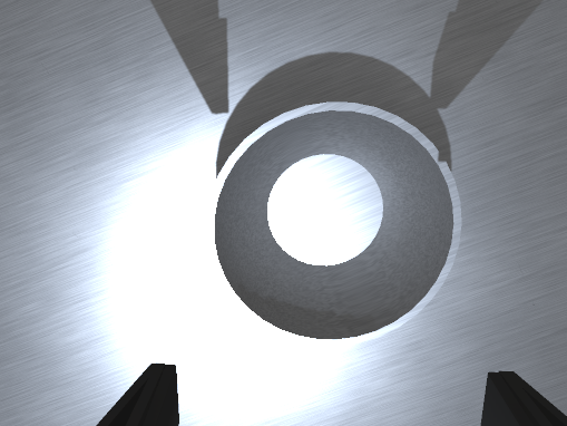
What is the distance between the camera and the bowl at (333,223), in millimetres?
Looks like 219 mm.
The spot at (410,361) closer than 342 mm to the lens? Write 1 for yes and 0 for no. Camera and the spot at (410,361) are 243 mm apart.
1
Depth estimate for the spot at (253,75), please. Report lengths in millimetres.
It's 204 mm away.
